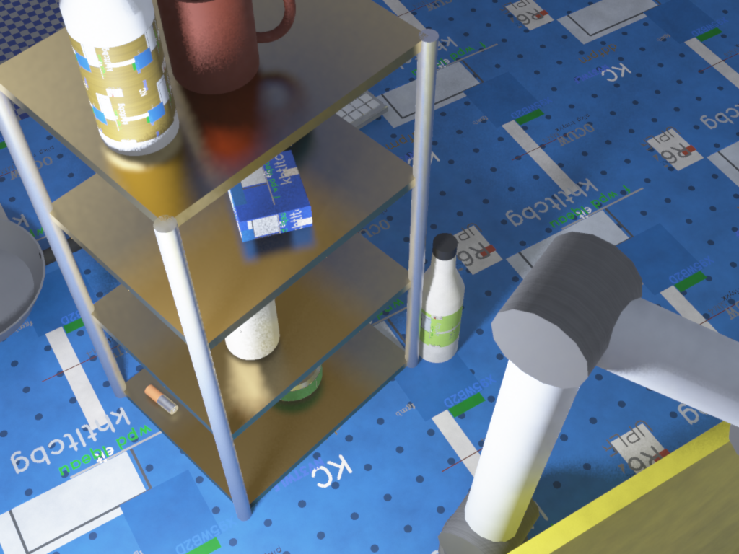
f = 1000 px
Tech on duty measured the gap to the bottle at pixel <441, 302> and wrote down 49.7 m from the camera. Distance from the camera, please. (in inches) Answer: About 49.7 in, going by the photo. Is 49.7 m a typo?
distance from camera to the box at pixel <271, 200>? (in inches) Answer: Approx. 39.5 in.
